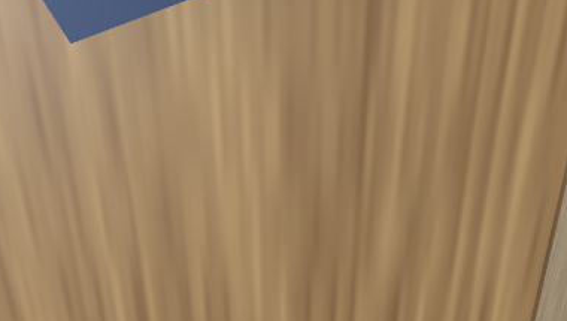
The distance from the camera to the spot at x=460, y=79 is 21.1 centimetres.
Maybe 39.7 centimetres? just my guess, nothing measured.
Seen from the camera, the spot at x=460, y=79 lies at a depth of 21.1 centimetres.
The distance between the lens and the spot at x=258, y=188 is 23.5 centimetres.
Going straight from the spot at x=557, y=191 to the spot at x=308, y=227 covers 7 centimetres.
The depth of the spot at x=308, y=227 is 24 centimetres.
